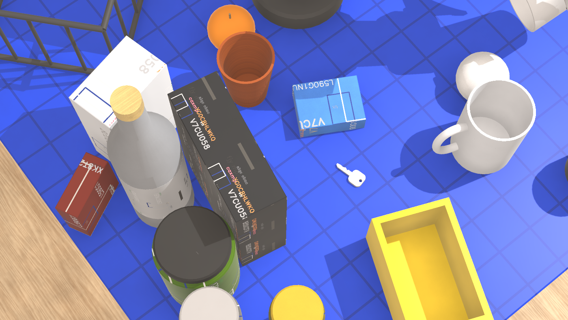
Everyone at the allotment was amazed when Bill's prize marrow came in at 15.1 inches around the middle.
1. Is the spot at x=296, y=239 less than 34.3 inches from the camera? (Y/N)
N
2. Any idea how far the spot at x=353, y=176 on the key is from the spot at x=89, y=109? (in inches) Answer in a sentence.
I'd say 13.4 inches.
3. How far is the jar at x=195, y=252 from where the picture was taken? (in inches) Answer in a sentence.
The depth is 38.4 inches.
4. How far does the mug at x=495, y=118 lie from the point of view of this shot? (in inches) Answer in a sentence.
It's 46.4 inches away.
